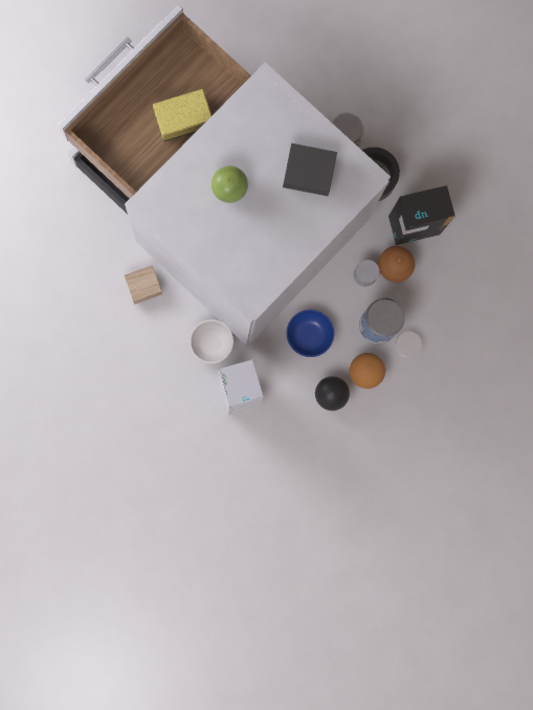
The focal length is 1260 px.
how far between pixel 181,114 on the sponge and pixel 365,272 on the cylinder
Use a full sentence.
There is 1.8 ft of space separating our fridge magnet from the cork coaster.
The vector from pixel 181,114 on the sponge to pixel 365,272 on the cylinder has a length of 1.6 ft.
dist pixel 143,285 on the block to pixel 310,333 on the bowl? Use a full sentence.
The direct distance between pixel 143,285 on the block and pixel 310,333 on the bowl works out to 1.1 ft.
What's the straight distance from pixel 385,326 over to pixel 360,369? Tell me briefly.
The 3D distance between pixel 385,326 and pixel 360,369 comes to 0.3 ft.
